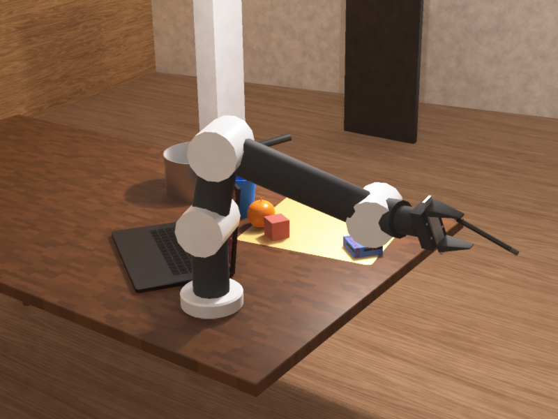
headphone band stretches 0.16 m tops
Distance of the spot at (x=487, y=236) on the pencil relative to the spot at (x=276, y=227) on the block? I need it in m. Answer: 0.67 m
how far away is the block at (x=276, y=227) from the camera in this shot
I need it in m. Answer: 2.13 m
